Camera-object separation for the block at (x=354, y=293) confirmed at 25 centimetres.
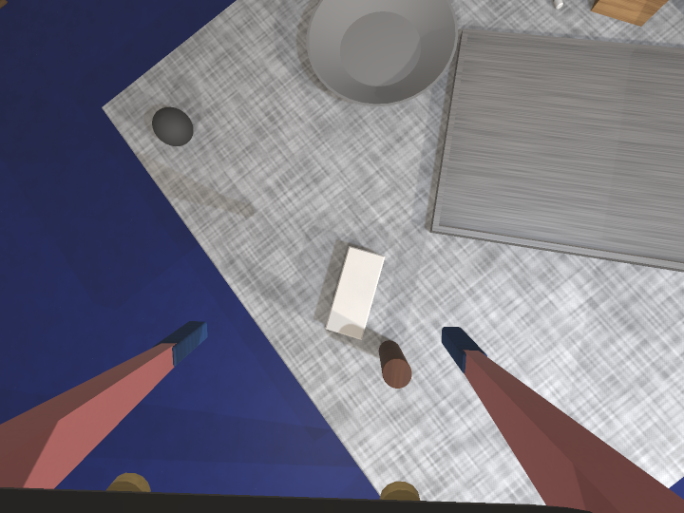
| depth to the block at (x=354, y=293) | 25 centimetres |
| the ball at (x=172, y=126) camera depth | 27 centimetres |
